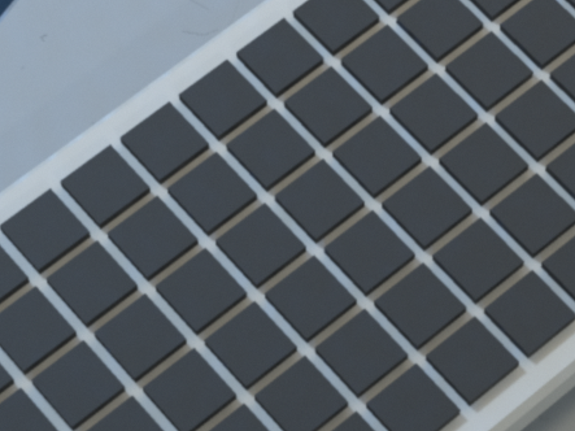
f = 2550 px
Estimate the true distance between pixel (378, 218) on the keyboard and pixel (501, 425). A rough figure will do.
6 centimetres
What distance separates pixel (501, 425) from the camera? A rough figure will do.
61 centimetres
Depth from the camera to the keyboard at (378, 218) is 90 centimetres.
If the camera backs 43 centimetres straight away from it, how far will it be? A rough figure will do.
133 centimetres
